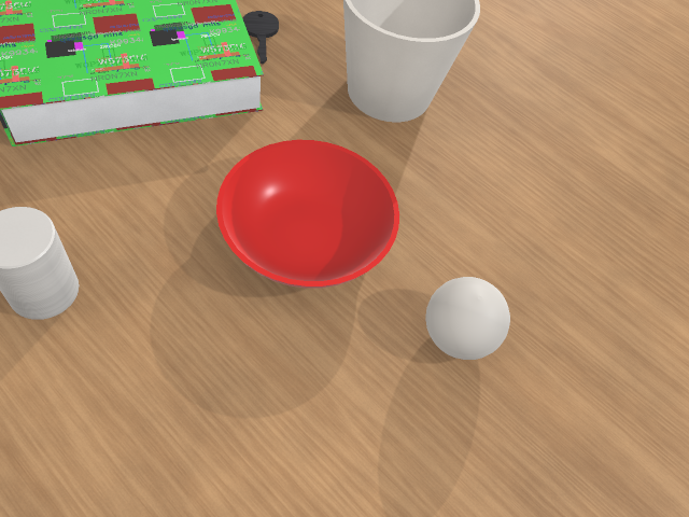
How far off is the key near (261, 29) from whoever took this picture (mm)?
459 mm
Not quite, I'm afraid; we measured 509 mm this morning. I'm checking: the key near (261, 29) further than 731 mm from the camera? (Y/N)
N
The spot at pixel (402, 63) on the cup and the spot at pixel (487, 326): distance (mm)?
187 mm
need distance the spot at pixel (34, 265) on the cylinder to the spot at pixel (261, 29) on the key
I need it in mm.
284 mm
